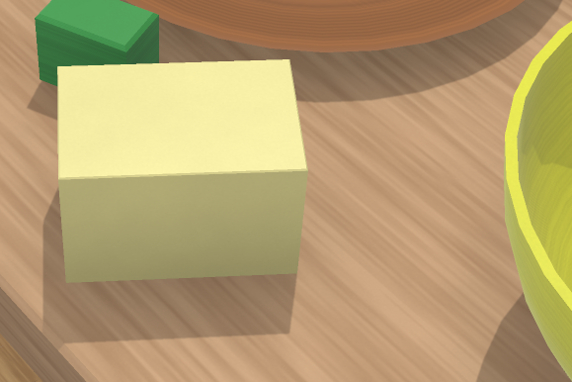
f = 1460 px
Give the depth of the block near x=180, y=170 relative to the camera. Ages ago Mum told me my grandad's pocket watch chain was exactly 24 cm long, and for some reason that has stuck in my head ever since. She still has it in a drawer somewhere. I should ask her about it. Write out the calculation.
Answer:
Actual size ≈ 6.7 cm
Endpoints: (58, 174), (307, 164)
Size in pixels = √((307 - 58)² + (174 - 164)²) = 249 px
Depth = focal length × actual size / size in pixels = 1460 × 6.7 / 249 = 39.3 cm
